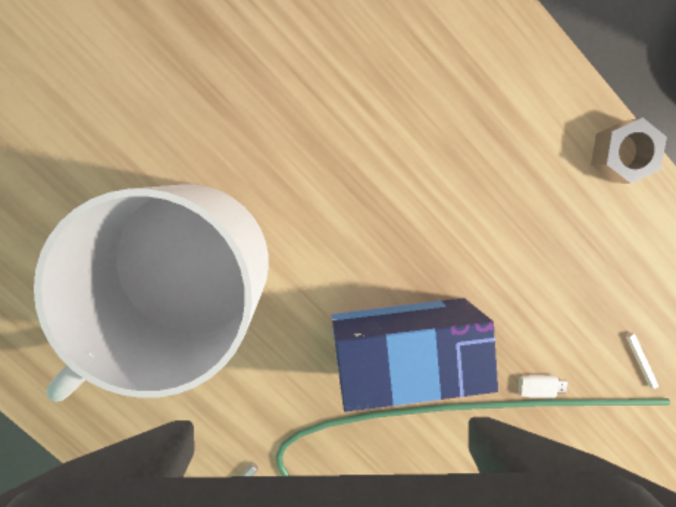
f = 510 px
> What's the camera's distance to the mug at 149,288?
30.2 cm
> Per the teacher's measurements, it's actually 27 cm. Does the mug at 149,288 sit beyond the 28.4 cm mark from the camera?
No
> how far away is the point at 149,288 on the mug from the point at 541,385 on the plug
22.1 cm
